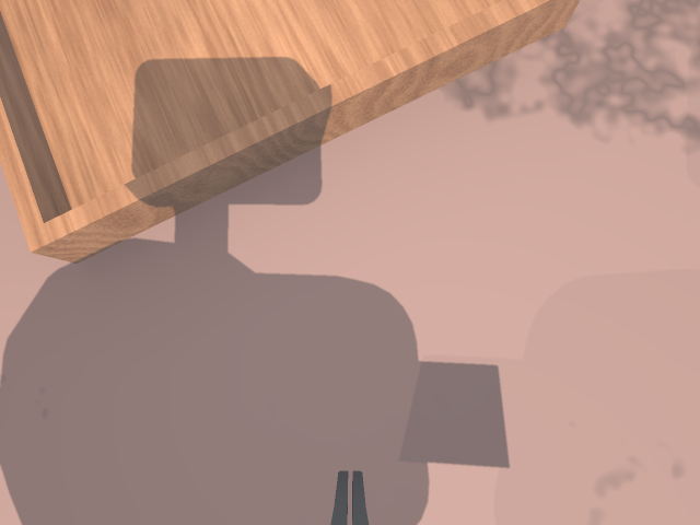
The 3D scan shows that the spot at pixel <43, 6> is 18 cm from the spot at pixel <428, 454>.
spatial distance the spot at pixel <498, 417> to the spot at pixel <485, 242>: 5 cm.
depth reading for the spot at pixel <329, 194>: 13 cm.
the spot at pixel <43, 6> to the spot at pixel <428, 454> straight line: 18 cm.
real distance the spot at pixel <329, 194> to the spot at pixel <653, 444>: 11 cm.
